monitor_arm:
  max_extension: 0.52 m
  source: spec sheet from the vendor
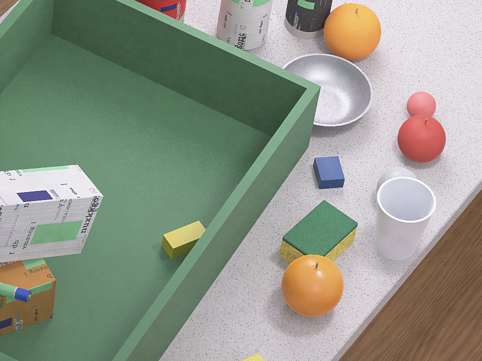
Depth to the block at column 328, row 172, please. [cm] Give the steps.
Actual size ≈ 3.7 cm
Endpoints: (315, 173), (342, 171)
Size in the image = √((342 - 315)² + (173 - 171)²) = 27 px
Focal length ≈ 2610 px
Depth = focal length · actual size / size in the image = 2610 · 3.7 / 27 = 357.7 cm
